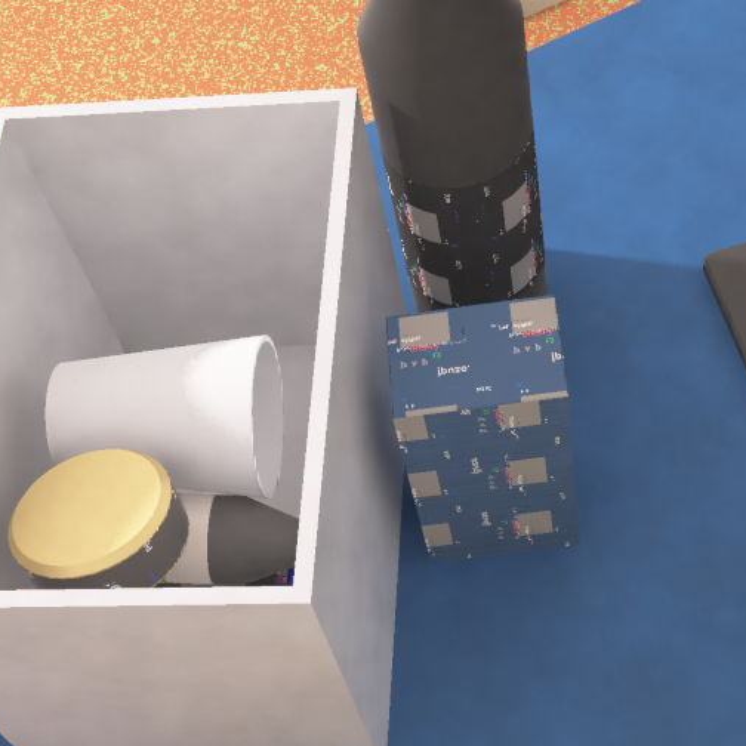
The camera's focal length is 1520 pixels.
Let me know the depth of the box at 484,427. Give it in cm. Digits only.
78.2
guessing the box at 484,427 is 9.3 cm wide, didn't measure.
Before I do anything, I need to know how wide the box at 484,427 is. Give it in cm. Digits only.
8.8
